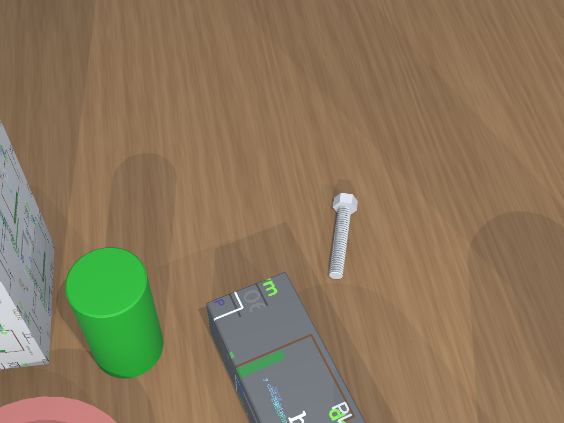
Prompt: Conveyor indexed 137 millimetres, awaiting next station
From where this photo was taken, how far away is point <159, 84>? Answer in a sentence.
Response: Along the camera's viewing axis, point <159, 84> is 519 millimetres out.

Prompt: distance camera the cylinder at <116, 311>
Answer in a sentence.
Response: The z-distance from the camera to the cylinder at <116, 311> is 344 millimetres.

